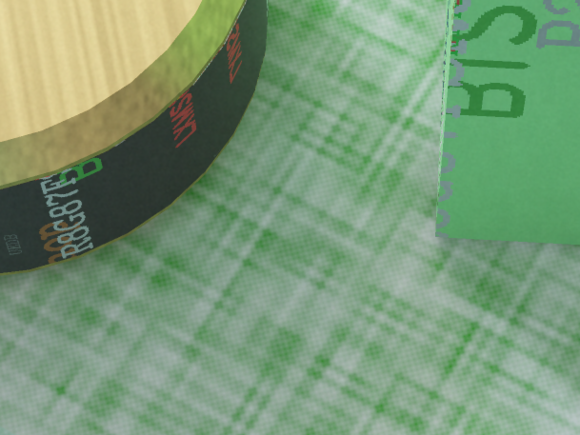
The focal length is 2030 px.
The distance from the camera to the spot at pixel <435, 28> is 312 millimetres.
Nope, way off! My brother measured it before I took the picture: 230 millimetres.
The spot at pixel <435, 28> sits 230 millimetres from the camera.
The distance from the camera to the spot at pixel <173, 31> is 200 millimetres.
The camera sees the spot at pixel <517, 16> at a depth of 177 millimetres.
